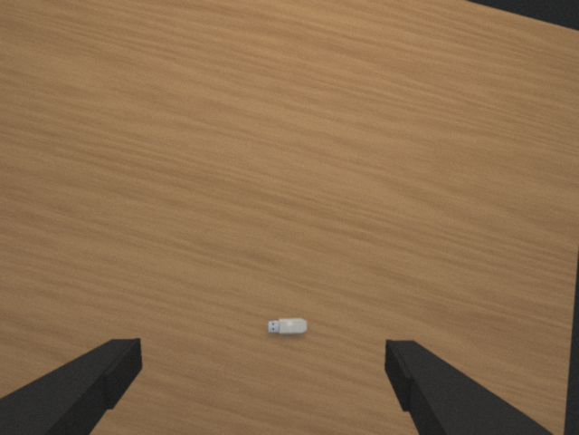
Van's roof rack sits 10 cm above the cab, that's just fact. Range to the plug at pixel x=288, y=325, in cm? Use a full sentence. In camera coordinates, the plug at pixel x=288, y=325 has a depth of 37.5 centimetres.
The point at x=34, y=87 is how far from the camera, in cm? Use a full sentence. The distance between the lens and the point at x=34, y=87 is 43.2 centimetres.
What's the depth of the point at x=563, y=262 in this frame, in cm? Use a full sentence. Measured from the camera, the point at x=563, y=262 is 41.6 centimetres away.
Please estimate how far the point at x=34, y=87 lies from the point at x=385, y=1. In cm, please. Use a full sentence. A straight line from the point at x=34, y=87 to the point at x=385, y=1 would be 48.2 centimetres long.
